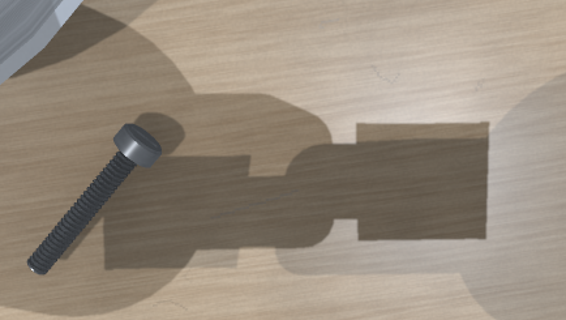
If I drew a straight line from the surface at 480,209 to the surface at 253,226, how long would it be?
2.3 inches.
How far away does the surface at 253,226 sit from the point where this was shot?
8.7 inches.
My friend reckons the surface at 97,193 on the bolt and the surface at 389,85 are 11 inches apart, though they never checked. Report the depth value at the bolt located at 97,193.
8.2 inches.
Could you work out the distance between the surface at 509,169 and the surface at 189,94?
3.3 inches.
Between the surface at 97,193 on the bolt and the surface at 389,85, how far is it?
3 inches.
